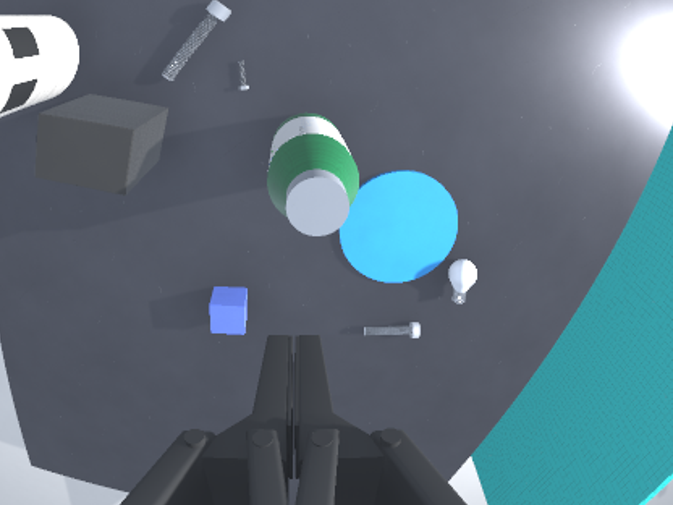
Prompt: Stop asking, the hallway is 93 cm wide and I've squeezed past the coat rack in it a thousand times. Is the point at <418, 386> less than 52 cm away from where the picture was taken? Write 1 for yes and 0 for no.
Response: 1

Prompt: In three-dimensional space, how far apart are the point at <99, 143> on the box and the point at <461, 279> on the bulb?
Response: About 28.4 cm

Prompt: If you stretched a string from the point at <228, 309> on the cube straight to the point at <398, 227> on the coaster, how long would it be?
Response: About 15 cm

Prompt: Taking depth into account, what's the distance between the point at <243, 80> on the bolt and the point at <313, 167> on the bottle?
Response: About 11.5 cm

